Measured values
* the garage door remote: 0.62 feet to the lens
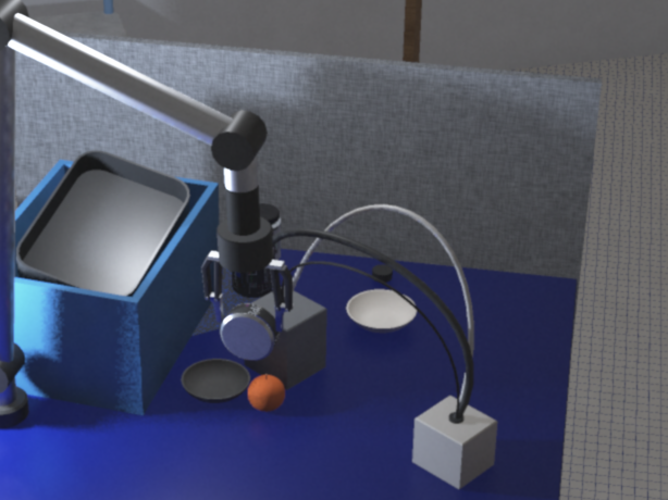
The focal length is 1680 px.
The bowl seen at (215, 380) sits 9.2 feet from the camera.
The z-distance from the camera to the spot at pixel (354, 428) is 8.9 feet.
